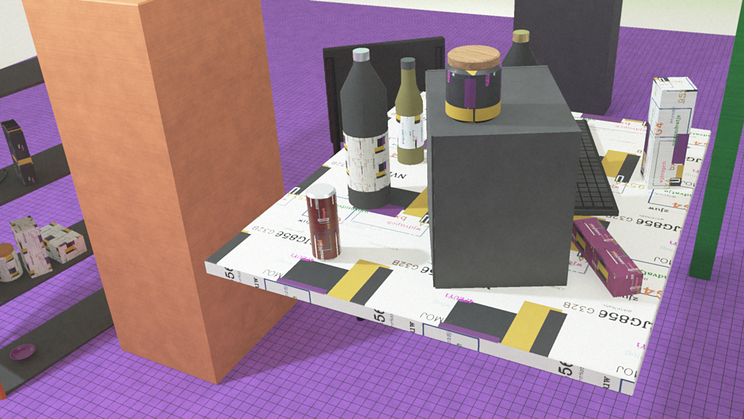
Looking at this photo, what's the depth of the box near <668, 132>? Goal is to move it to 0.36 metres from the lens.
About 1.42 metres
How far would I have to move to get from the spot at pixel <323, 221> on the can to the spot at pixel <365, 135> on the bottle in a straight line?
About 0.21 metres
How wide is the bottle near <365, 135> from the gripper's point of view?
About 0.08 metres
